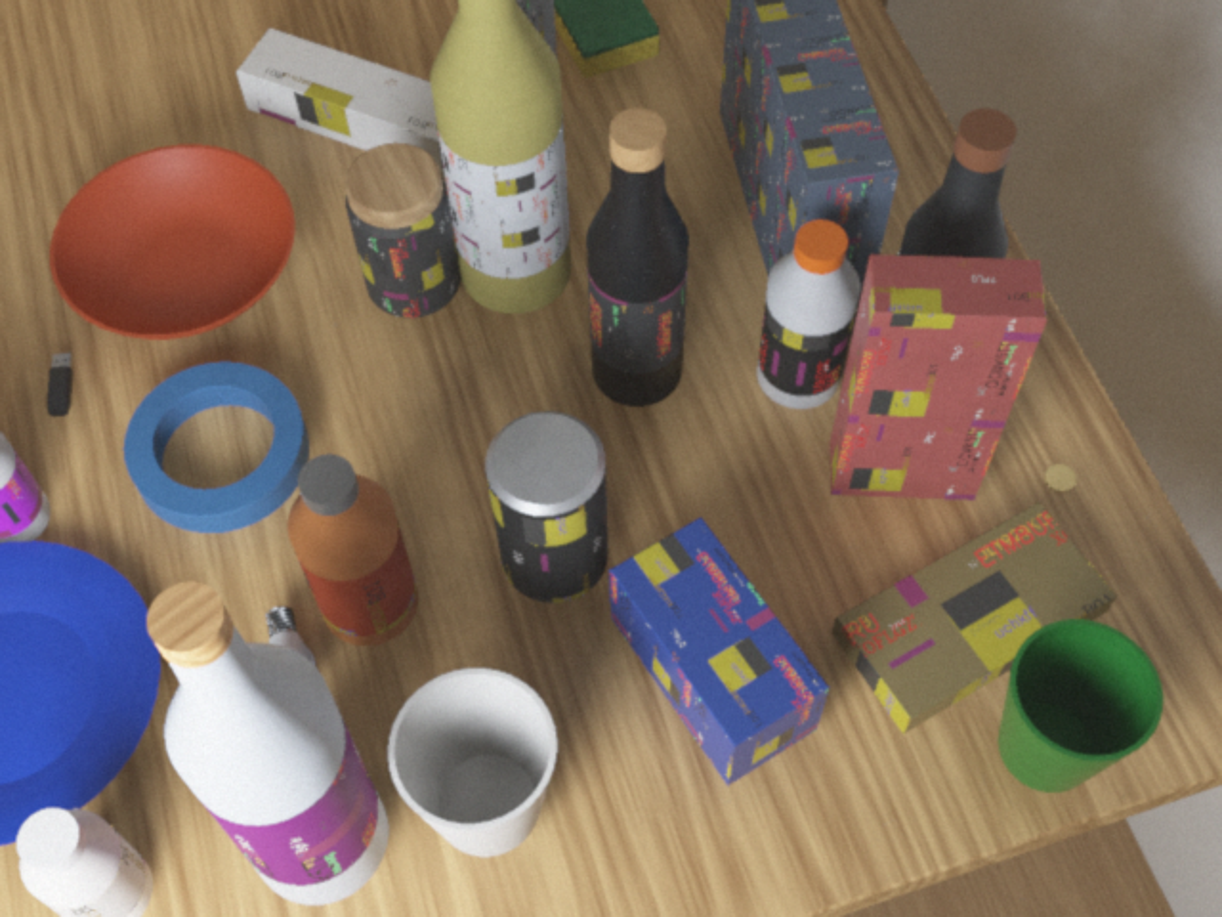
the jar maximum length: 4.6 in
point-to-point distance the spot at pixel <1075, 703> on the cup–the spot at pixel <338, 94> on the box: 25.2 in
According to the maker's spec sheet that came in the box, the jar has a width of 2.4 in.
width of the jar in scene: 2.4 in
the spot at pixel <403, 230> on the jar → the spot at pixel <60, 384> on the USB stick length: 9.9 in
